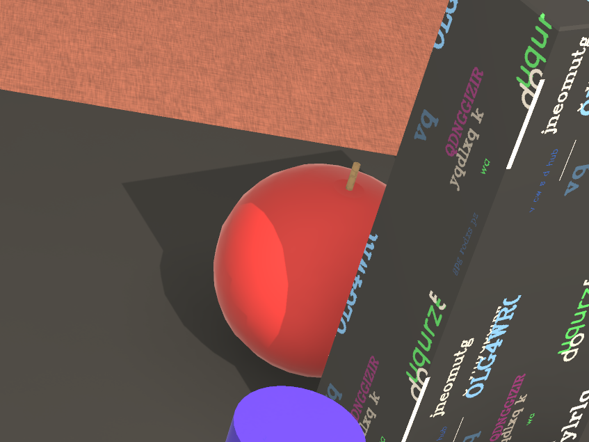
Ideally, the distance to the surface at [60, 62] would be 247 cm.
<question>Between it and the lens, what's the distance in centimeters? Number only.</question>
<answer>248.7</answer>
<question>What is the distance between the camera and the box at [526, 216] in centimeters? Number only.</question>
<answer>49.5</answer>
